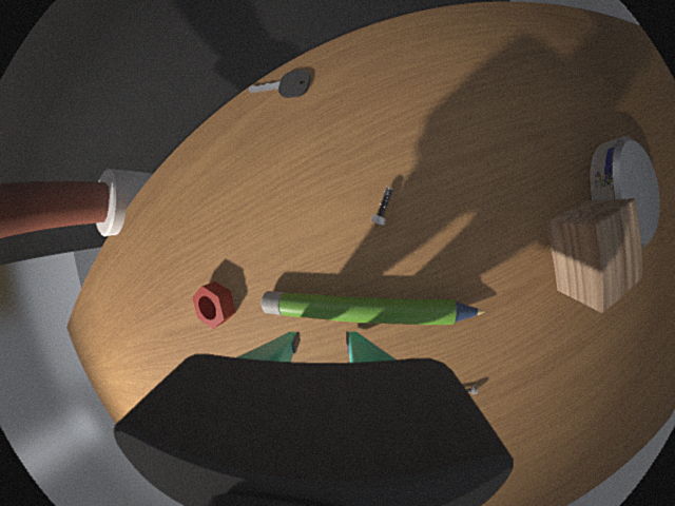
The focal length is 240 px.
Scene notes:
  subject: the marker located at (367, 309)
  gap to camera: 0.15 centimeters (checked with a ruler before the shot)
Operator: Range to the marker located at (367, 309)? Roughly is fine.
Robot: 0.15 centimeters can't be right. It looks like about 14 centimeters.
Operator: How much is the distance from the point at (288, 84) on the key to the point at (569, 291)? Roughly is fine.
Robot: 25 centimeters.
